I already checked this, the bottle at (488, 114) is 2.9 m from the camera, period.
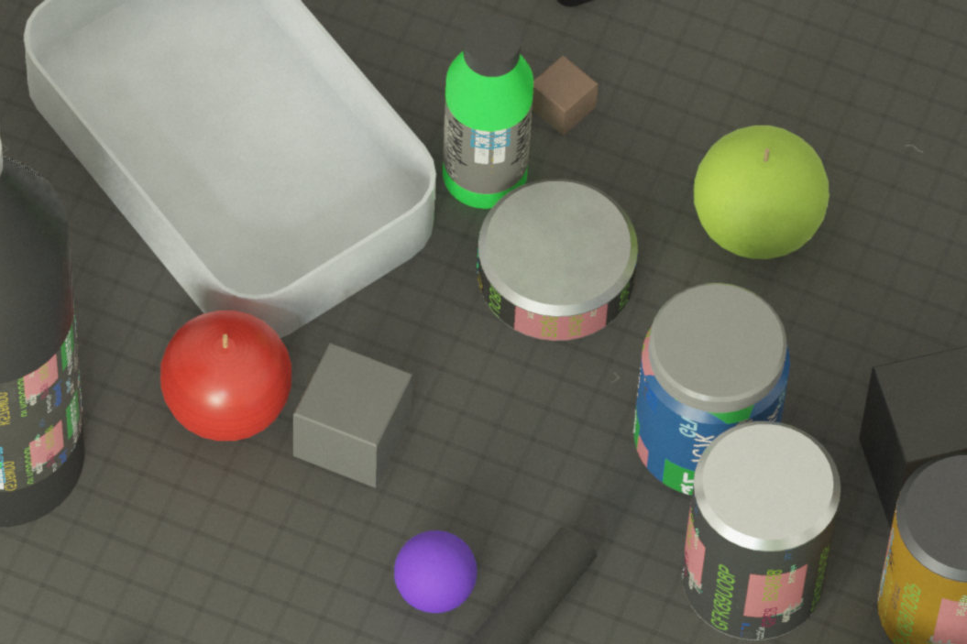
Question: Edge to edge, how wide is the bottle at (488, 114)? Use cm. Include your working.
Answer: Depth = 290.0 cm (given)
Edge pixels: (445, 109), (530, 114)
Size in pixels = √((530 - 445)² + (114 - 109)²) = 85 px
Focal length ≈ 5470 px
True size = depth · size in pixels / focal length = 290.0 · 85 / 5470 = 4.5 cm
